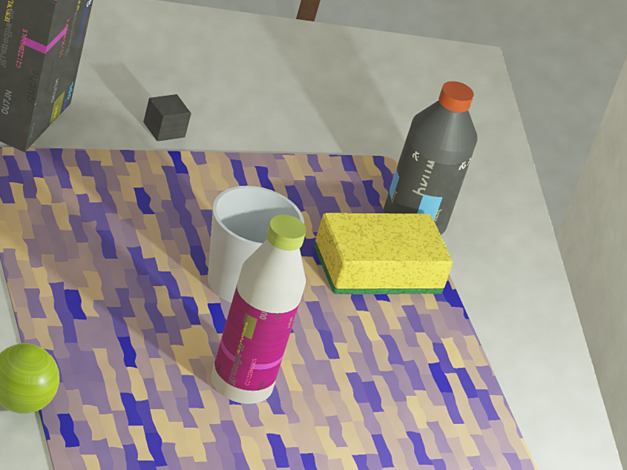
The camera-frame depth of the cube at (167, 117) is 228 cm.
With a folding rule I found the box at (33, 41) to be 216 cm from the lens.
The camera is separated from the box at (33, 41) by 216 cm.
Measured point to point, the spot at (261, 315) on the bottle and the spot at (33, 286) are 23 cm apart.
